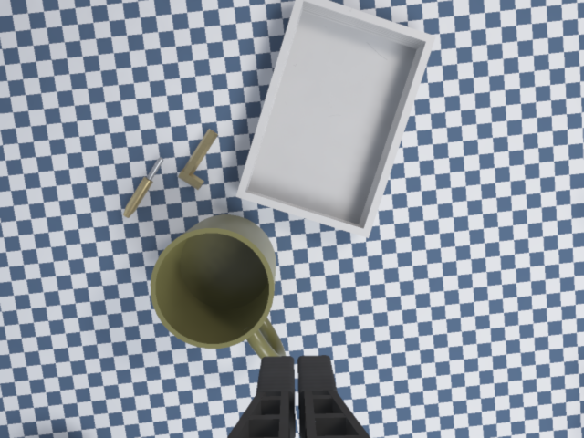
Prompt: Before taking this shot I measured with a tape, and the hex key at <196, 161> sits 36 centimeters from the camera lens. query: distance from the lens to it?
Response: 36 centimeters

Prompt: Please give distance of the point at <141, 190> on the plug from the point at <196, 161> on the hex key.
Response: 4.5 centimeters

